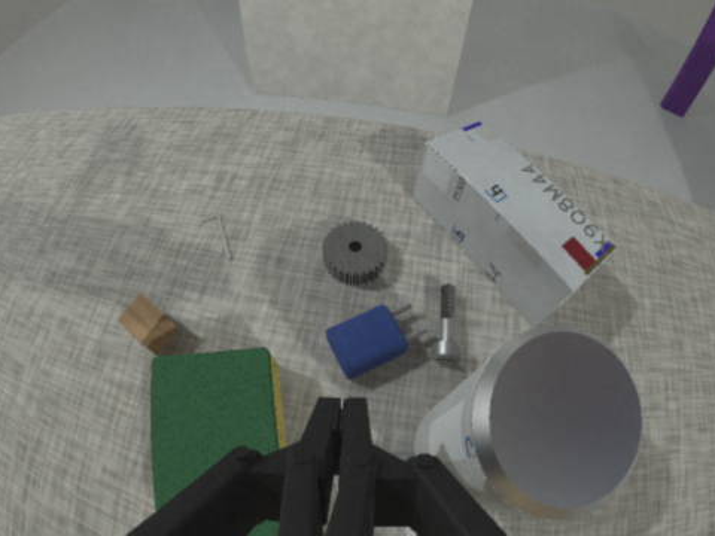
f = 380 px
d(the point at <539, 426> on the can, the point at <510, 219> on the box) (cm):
14.7
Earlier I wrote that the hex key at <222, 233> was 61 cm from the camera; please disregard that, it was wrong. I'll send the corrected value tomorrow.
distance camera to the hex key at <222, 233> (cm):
27.6
